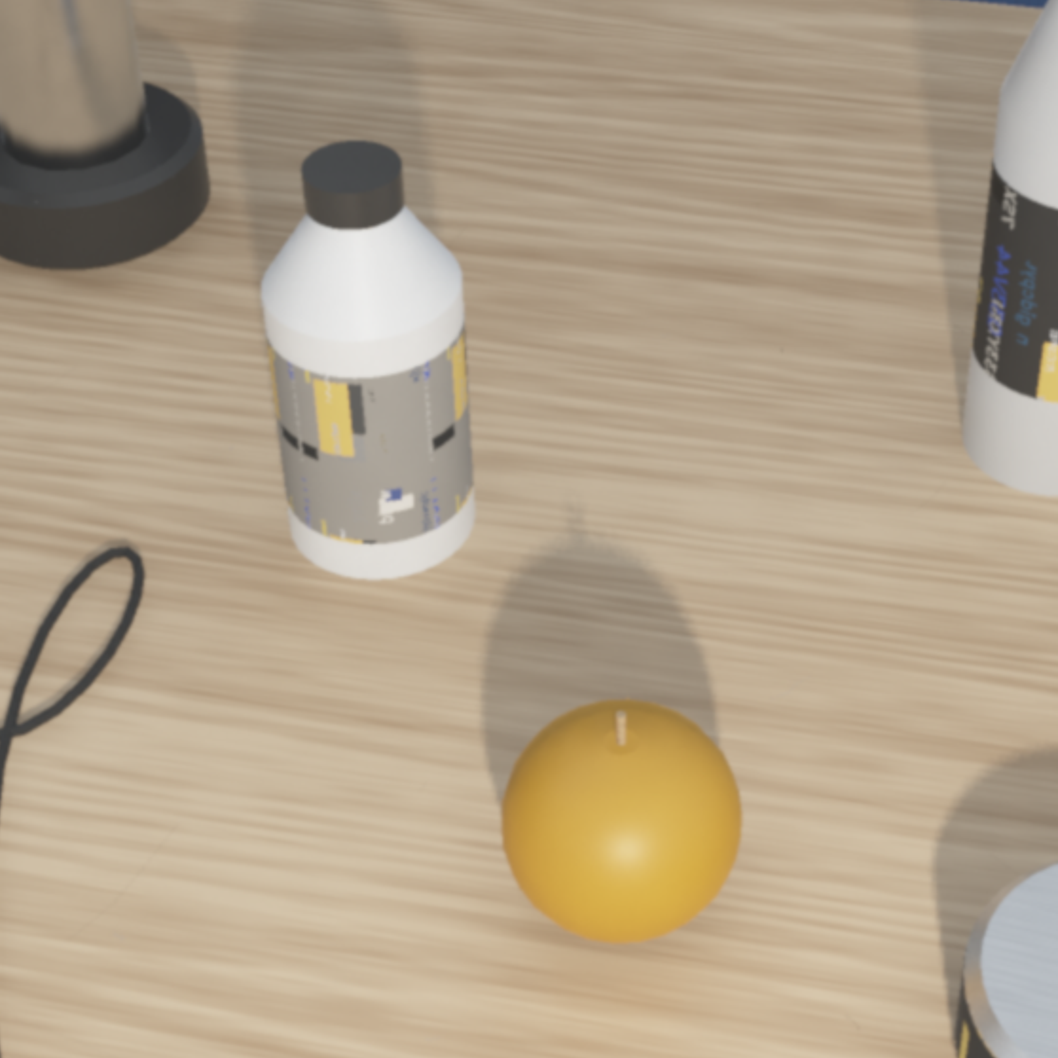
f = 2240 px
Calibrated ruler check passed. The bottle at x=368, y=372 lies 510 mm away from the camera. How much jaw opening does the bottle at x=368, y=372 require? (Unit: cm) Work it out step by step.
Depth ≈ 51.0 cm, as given
Endpoints: (270, 365), (465, 353)
Apparent size = √((465 - 270)² + (365 - 353)²) = 195 px
Real size = depth × apparent size / focal length = 51.0 × 195 / 2240 = 4.4 cm
